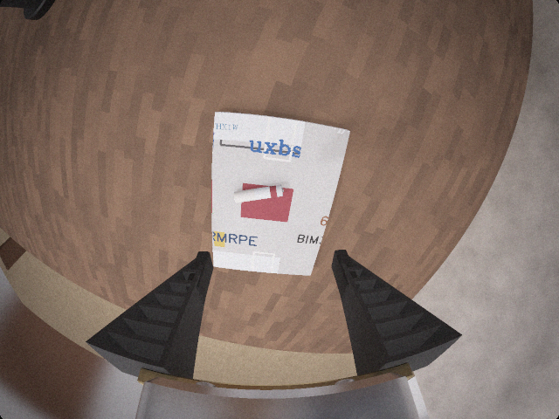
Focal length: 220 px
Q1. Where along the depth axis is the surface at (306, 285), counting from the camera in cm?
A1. Depth: 27.8 cm.

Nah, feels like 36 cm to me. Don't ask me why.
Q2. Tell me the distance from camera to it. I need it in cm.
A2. Roughly 27.8 cm.

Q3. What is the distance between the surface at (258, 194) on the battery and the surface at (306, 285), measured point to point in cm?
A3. approx 15.5 cm

